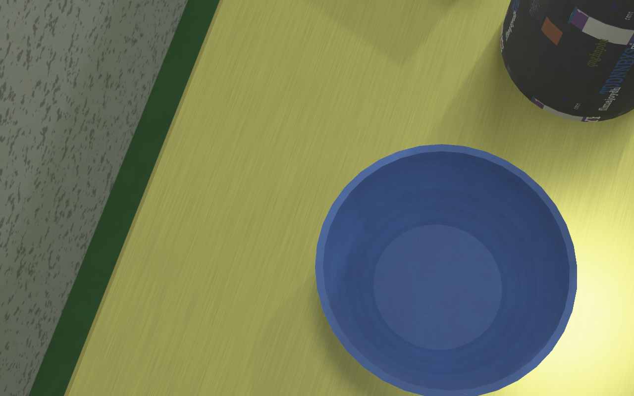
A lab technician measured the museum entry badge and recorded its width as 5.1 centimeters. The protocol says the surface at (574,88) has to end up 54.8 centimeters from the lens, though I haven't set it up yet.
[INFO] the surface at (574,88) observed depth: 48.5 centimeters.
